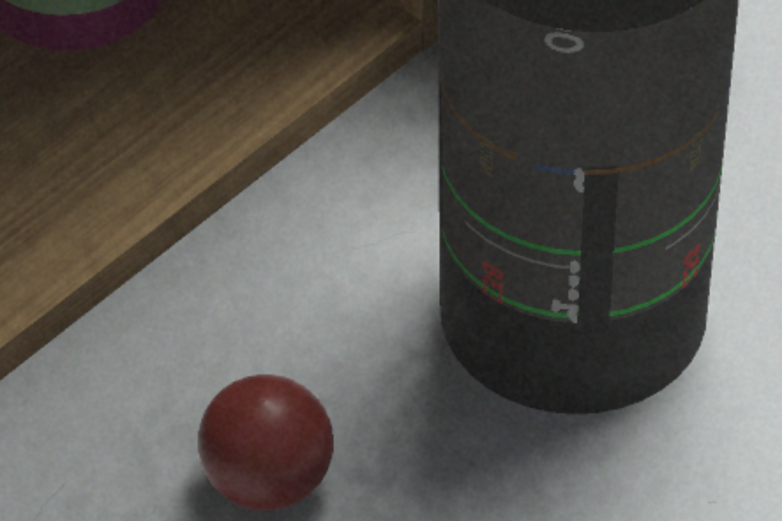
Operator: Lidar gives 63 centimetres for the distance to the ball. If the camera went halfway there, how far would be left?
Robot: 31.5 centimetres
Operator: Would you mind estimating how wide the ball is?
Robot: 2.6 centimetres
